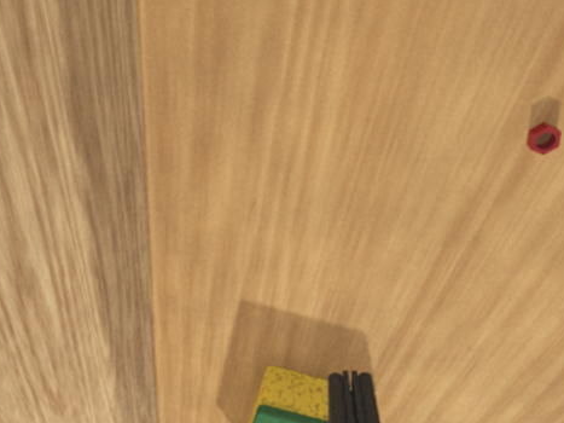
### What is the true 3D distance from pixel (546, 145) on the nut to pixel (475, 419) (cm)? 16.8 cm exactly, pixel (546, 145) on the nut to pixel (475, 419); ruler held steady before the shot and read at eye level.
16.8 cm

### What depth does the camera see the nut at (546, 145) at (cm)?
approximately 13.1 cm

